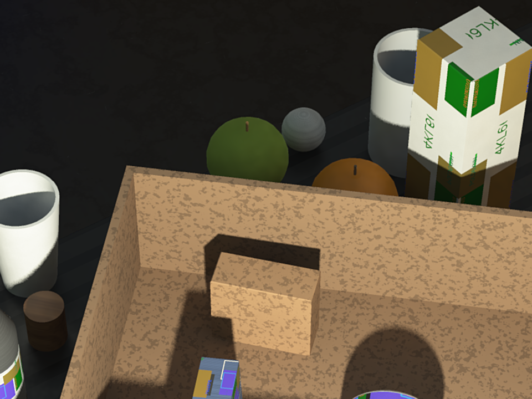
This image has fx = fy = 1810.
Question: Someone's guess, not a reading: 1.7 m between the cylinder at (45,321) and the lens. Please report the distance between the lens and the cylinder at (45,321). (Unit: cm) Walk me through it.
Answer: Real span ≈ 5.0 cm
Endpoints: (41, 291), (50, 350)
Apparent span = sqrt((50 - 41)^2 + (350 - 291)^2) = 60 px
Distance = focal length * real span / apparent span = 1810 * 5.0 / 60 = 150.8 cm
